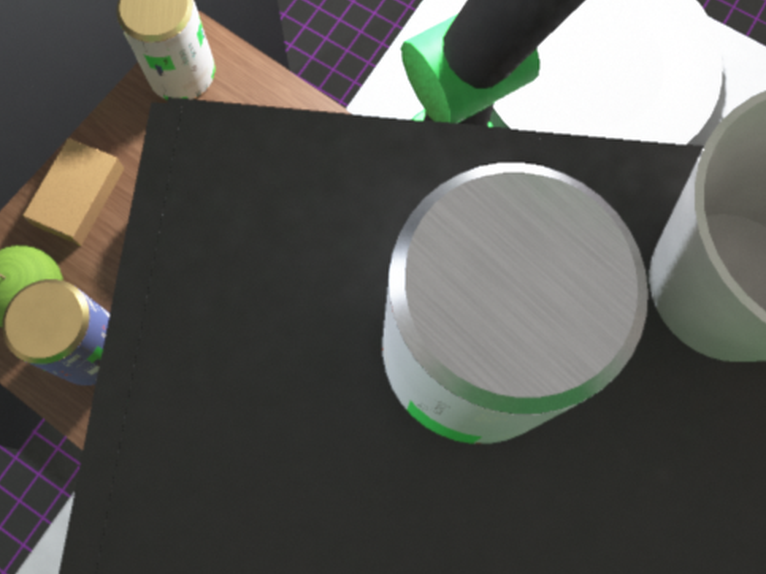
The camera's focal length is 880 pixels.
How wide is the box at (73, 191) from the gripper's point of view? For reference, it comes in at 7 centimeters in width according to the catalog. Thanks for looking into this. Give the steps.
Real size ≈ 7.0 cm (your figure)
So the width is 7.0 cm.
